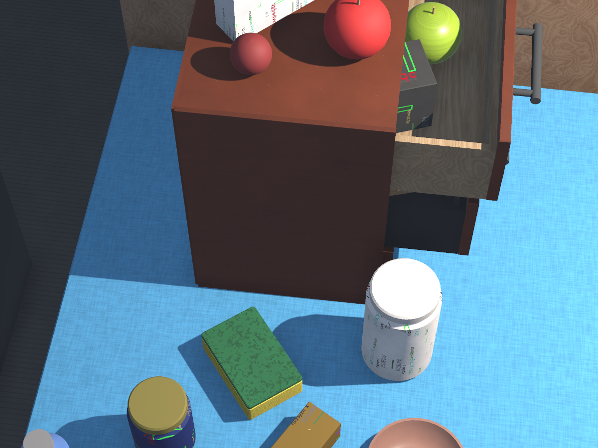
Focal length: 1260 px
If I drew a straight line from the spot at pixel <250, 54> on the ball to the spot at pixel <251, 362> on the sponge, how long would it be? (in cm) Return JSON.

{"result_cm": 39}

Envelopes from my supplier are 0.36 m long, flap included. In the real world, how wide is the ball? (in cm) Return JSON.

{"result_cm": 4}

